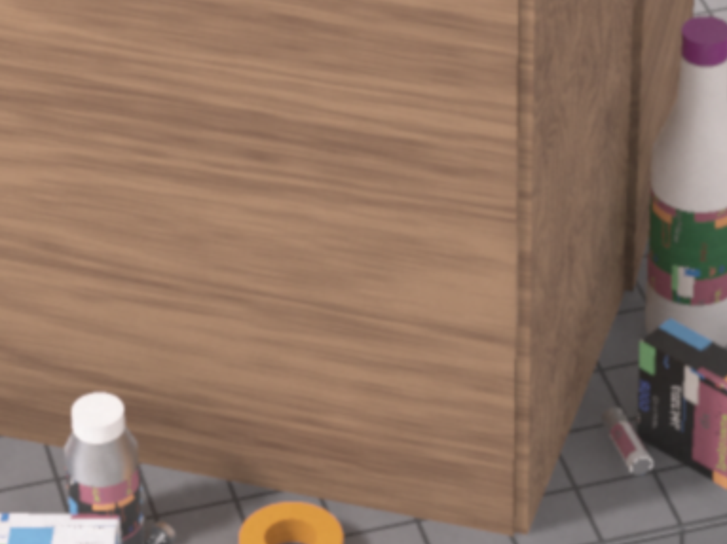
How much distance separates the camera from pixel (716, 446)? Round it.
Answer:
2.2 m
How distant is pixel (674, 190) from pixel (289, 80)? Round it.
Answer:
0.3 m
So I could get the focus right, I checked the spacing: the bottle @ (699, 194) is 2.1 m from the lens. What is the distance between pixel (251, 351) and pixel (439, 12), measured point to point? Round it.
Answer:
0.3 m
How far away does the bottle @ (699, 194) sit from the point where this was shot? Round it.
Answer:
2.1 m
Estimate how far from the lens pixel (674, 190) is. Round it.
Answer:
2.1 m
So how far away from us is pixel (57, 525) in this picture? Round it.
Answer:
2 m
